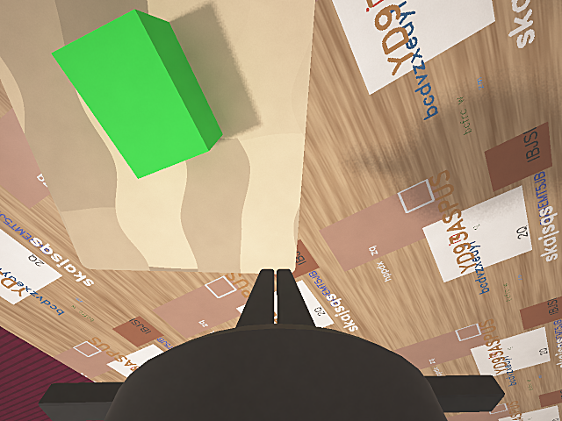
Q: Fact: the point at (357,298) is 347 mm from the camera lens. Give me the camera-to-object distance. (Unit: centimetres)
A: That's given as 34.7 cm.
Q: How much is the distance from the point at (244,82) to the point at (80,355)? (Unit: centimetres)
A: Straight line: 47.7 cm.
